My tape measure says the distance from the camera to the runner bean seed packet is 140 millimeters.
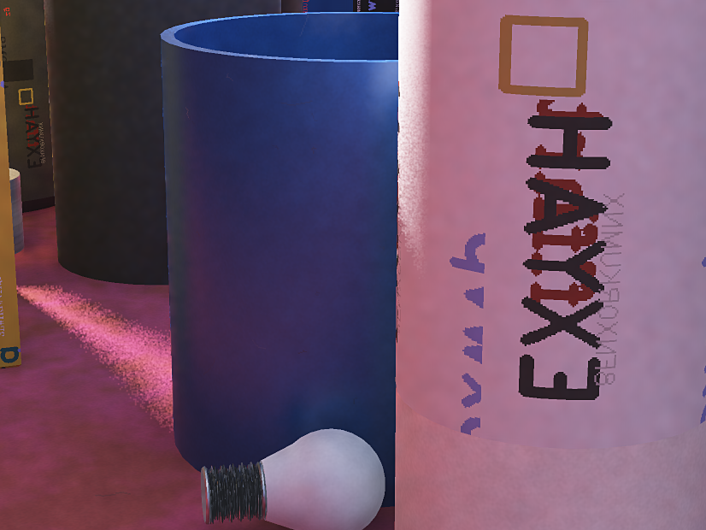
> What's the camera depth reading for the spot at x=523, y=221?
230 millimeters.
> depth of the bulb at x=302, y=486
284 millimeters.
